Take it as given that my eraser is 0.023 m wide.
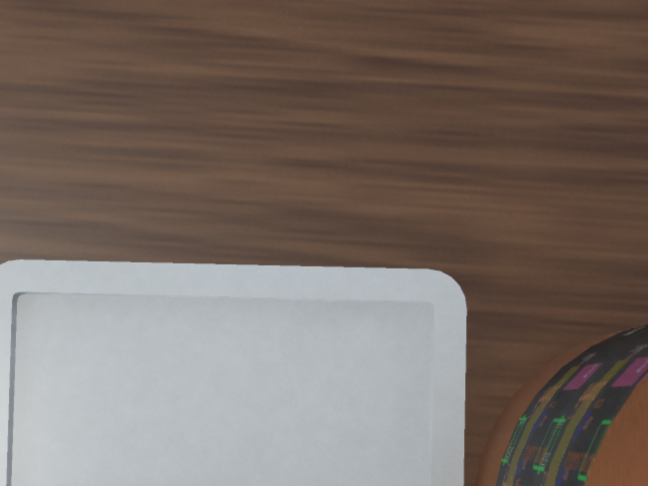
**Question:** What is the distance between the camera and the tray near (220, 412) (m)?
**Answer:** 0.445 m

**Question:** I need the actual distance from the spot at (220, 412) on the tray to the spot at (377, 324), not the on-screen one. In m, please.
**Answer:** 0.037 m

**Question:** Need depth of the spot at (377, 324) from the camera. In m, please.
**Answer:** 0.447 m

